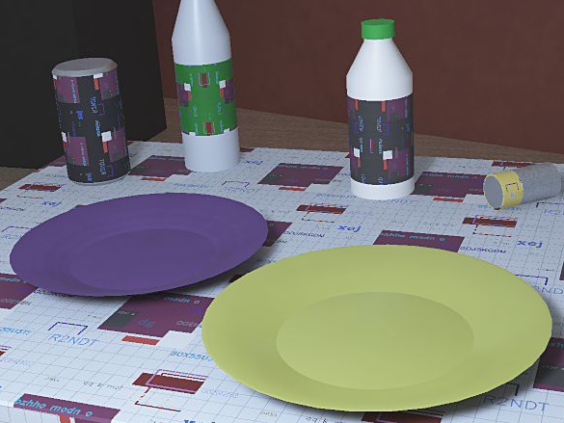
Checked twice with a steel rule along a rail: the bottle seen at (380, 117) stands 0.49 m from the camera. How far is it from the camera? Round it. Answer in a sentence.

It's 0.49 m away.

